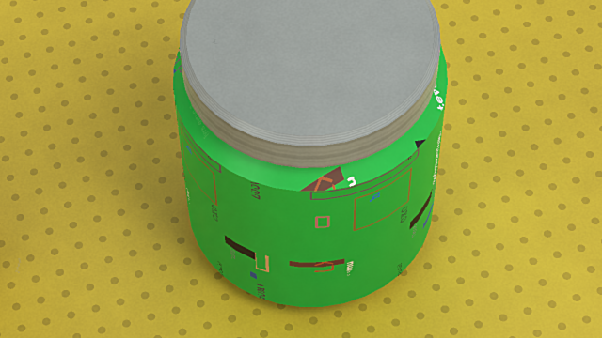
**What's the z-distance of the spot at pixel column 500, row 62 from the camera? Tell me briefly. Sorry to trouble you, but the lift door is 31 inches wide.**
The spot at pixel column 500, row 62 sits about 22.5 inches away.

